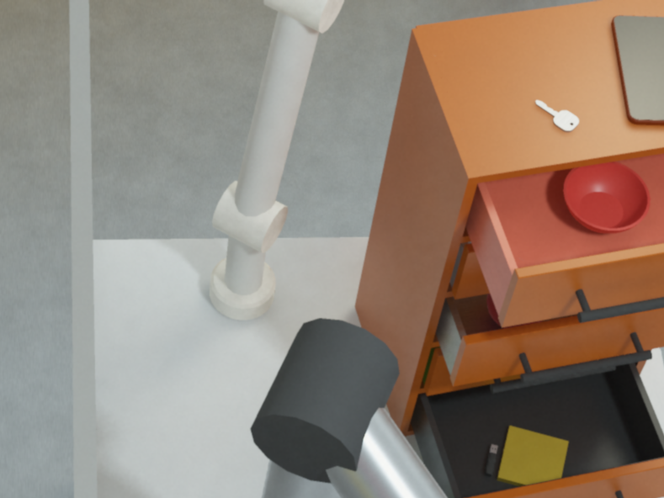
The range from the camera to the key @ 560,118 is 1.84 metres.
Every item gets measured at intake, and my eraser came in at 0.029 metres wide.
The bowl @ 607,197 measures 0.09 metres across.
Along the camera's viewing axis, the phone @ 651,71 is 1.89 metres out.
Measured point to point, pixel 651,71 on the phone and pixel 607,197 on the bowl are 0.14 metres apart.
